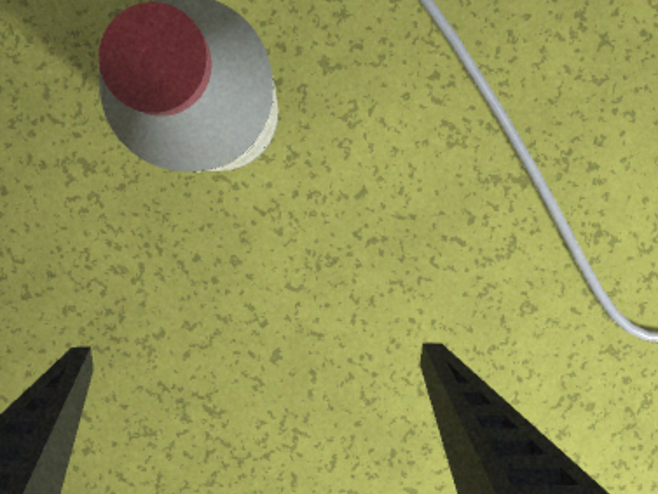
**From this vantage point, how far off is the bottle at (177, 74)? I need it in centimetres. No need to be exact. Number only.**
19

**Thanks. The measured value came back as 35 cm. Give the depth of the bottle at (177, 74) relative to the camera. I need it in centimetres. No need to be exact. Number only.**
35

